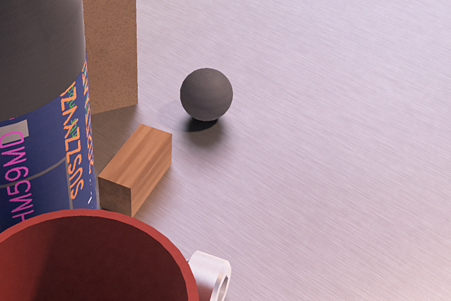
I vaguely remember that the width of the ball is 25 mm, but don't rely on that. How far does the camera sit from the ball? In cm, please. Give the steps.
Actual span ≈ 2.8 cm
Edges: (180, 94), (232, 94)
Span in the image = 232 − 180 = 52 px
Focal length ≈ 750 px
Depth = focal length × actual span / span in the image = 750 × 2.8 / 52 = 40.4 cm
